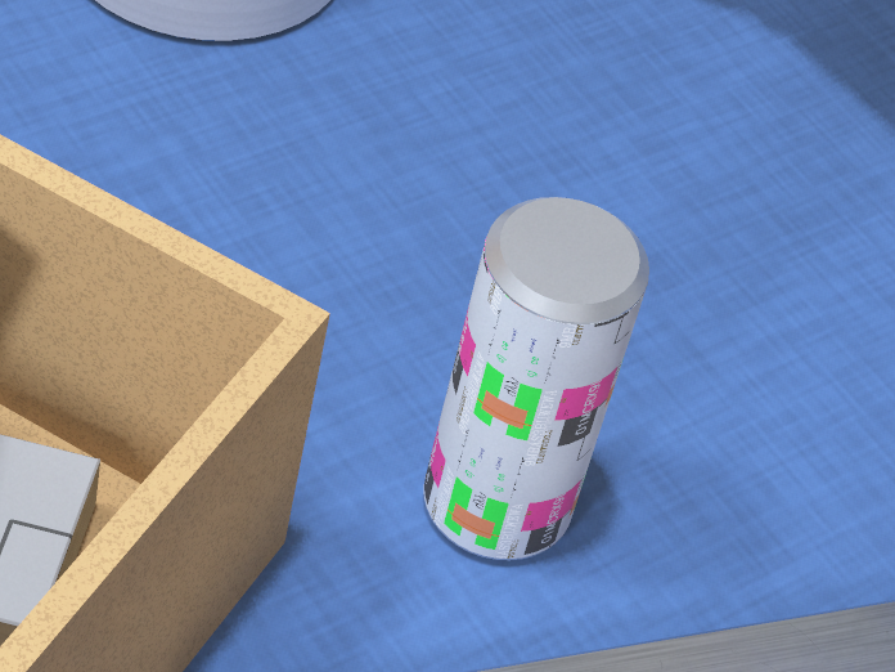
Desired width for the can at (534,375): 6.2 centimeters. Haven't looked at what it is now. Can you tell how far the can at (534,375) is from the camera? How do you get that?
Real span ≈ 5.2 cm
Opposite edges: (456, 355), (608, 402)
Span in the image = sqrt((608 - 456)^2 + (402 - 355)^2) = 159 px
Focal length ≈ 2600 px
Distance = focal length * real span / span in the image = 2600 * 5.2 / 159 = 85.0 cm
